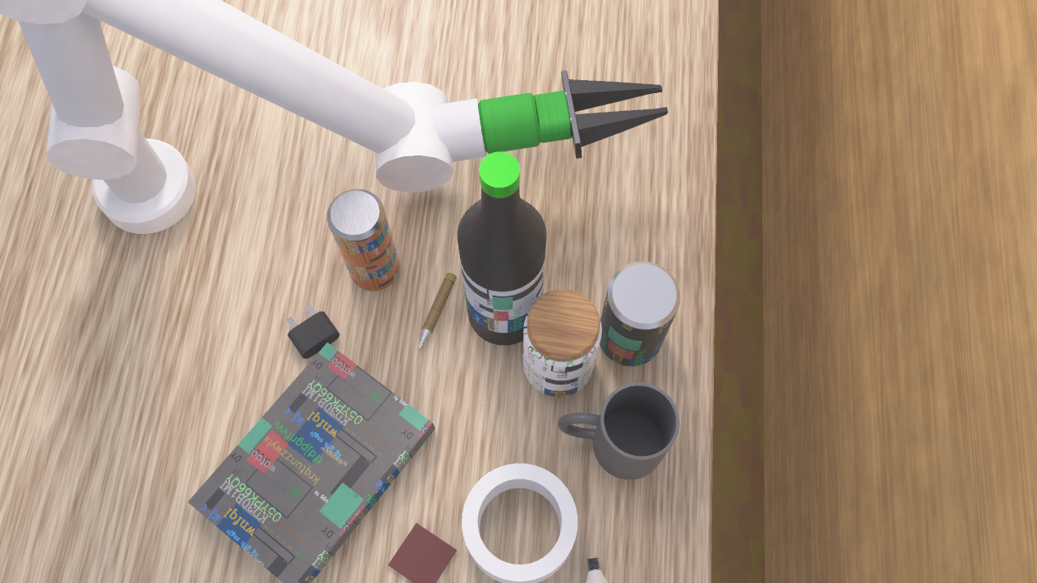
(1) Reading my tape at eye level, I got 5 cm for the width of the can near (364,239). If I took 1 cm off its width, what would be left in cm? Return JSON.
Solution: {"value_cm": 4}
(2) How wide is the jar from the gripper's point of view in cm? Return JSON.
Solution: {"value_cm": 6.9}
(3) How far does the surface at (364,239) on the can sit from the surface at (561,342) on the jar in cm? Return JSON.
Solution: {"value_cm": 20.5}
